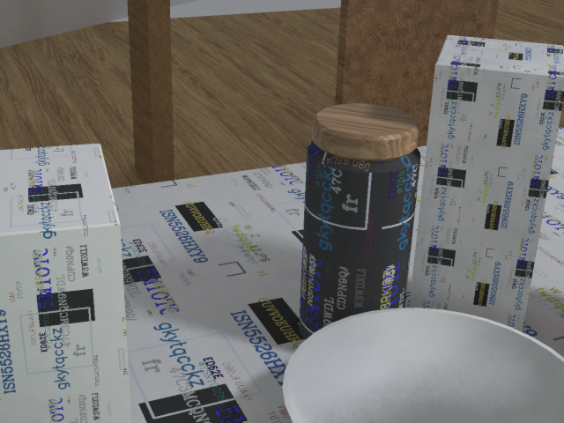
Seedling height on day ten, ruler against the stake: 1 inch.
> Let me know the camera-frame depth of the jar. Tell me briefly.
Its depth is about 19.3 inches.
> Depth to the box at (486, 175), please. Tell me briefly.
Its depth is about 19.3 inches.
